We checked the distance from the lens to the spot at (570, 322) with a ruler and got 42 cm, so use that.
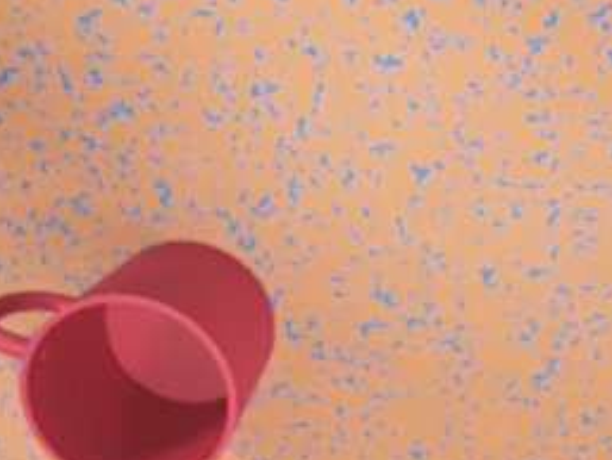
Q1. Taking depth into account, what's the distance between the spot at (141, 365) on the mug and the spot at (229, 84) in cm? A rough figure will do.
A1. 15

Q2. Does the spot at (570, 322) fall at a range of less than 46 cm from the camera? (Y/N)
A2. Y

